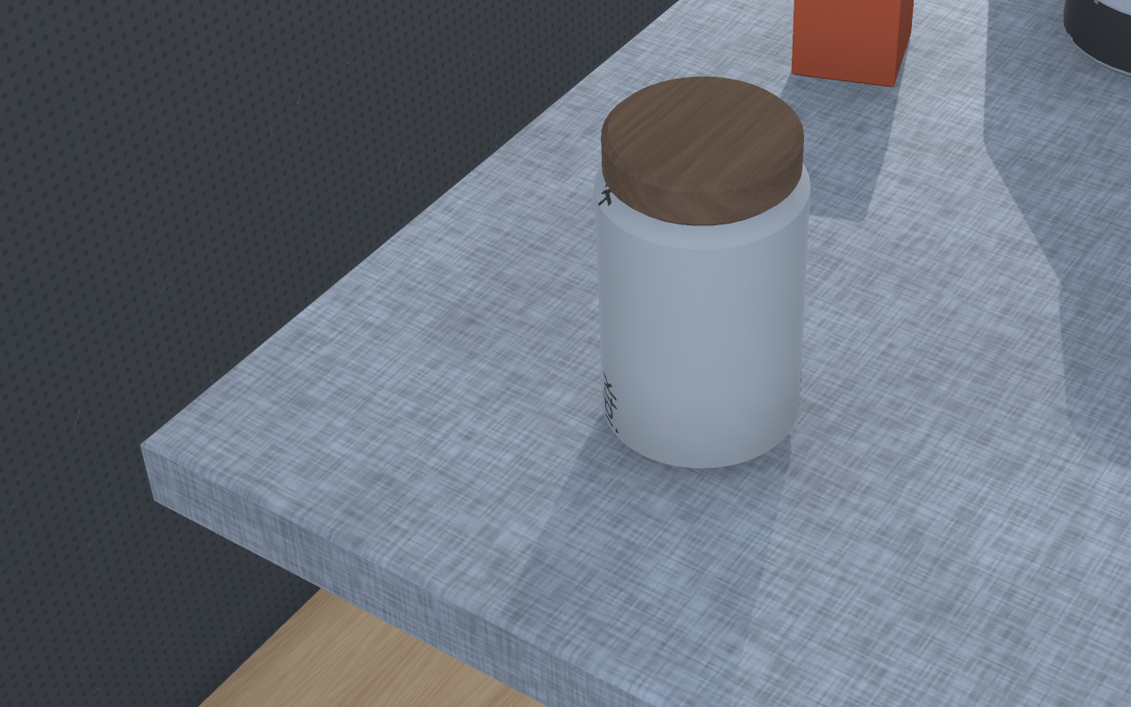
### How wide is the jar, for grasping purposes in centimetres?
Approx. 6.2 cm

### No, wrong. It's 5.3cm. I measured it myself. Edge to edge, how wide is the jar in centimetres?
5.3 cm

